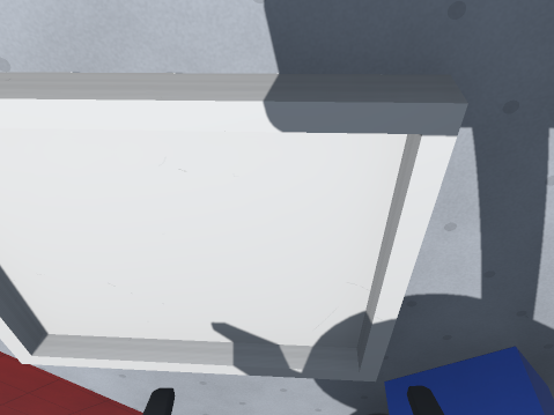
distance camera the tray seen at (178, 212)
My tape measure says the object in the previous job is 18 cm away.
approximately 10.9 cm
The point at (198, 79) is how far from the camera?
approximately 8.3 cm
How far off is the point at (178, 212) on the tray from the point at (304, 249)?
approximately 3.6 cm
